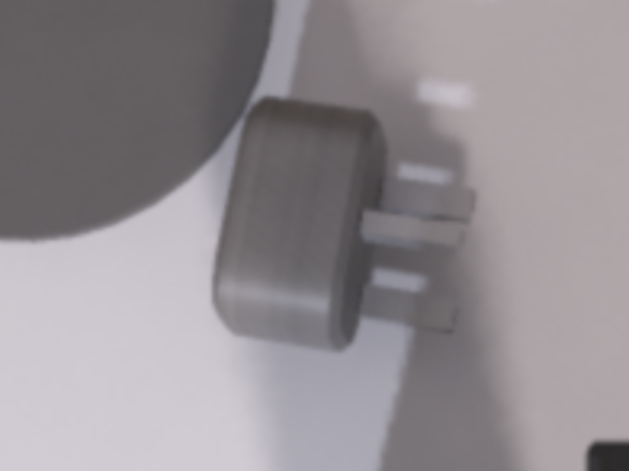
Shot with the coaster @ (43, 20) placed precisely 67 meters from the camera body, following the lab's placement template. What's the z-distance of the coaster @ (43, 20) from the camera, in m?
It looks closer to 0.332 meters, so I'd double-check that 67 meters.
